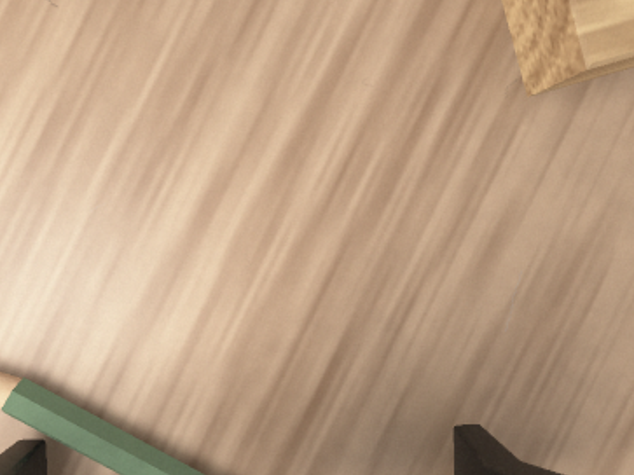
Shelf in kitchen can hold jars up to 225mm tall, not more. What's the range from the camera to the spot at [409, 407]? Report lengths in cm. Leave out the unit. 17.6
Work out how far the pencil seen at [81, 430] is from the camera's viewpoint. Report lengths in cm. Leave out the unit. 16
